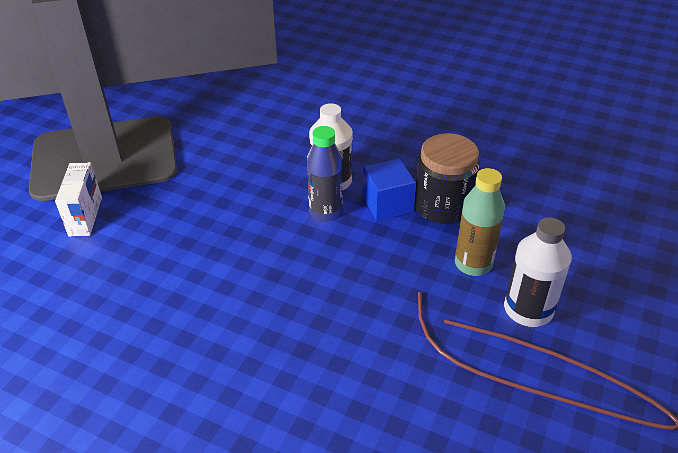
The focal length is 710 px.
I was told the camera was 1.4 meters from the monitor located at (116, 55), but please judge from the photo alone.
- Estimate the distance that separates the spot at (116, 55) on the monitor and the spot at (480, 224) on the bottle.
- approx 0.567 meters
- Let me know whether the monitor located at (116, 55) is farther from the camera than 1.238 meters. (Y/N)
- N.
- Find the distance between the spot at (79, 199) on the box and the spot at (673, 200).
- roughly 0.851 meters
